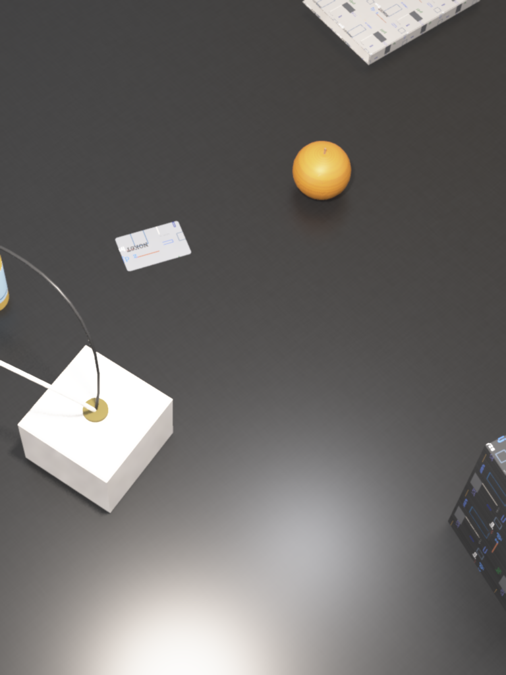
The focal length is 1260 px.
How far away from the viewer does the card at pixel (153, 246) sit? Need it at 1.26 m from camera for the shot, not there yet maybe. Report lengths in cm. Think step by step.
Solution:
Physical span ≈ 8.5 cm
Opposite edges: (121, 255), (184, 237)
Apparent span = sqrt((184 - 121)^2 + (255 - 237)^2) = 66 px
Depth = focal length * physical span / apparent span = 1260 * 8.5 / 66 = 162.3 cm
